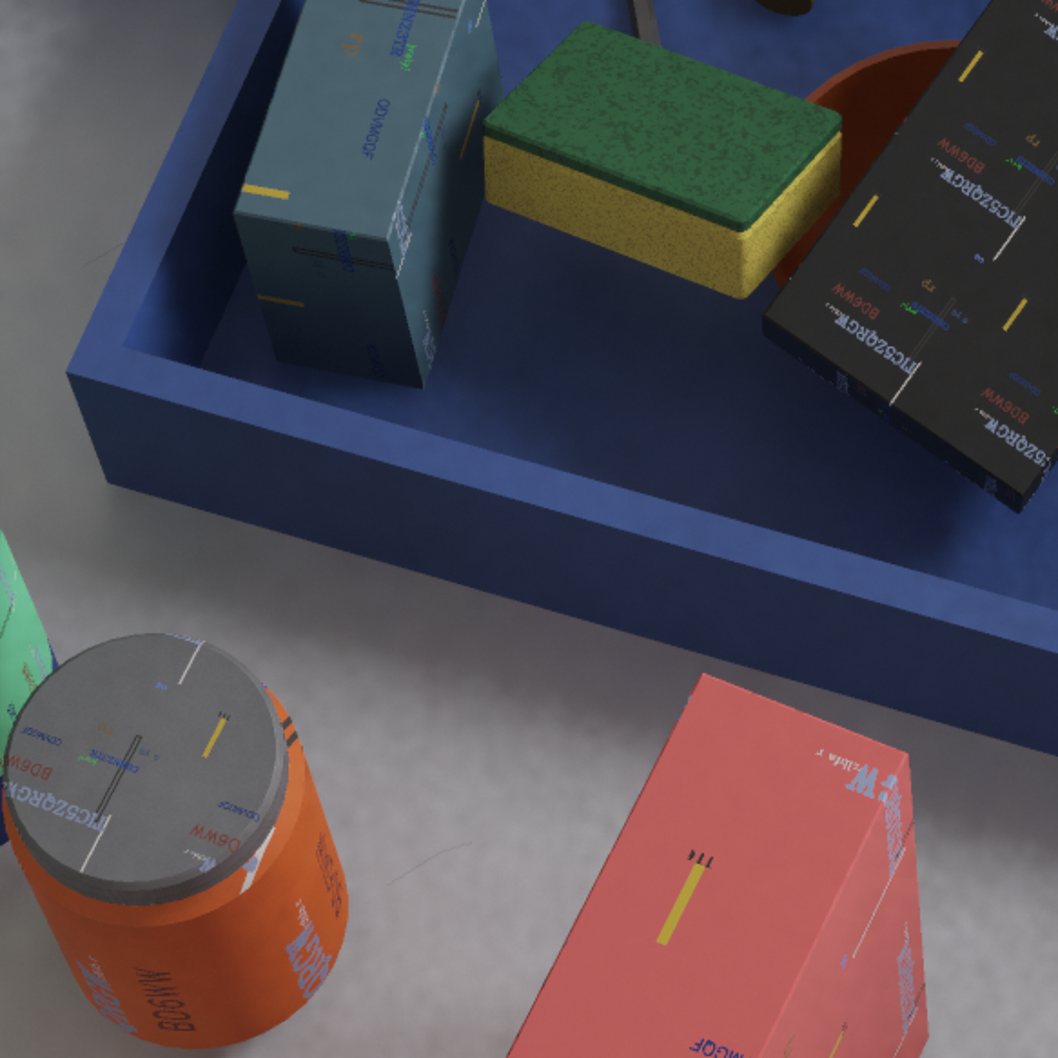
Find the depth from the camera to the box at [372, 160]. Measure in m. 1.52m.
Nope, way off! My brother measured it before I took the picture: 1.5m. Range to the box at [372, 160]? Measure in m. 1.5m.
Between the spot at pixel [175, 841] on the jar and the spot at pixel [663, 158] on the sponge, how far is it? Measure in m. 0.28m.
